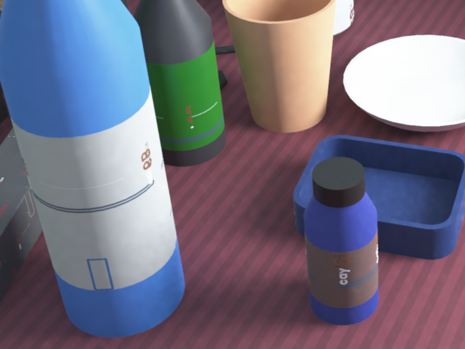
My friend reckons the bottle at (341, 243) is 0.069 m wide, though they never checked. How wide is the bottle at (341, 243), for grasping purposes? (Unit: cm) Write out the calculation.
Distance ≈ 54.8 cm
Endpoints: (305, 242), (377, 239)
Size in pixels = √((377 − 305)² + (242 − 239)²) = 72 px
Focal length ≈ 940 px
Real size = distance × size in pixels ÷ focal length = 54.8 × 72 ÷ 940 = 4.2 cm
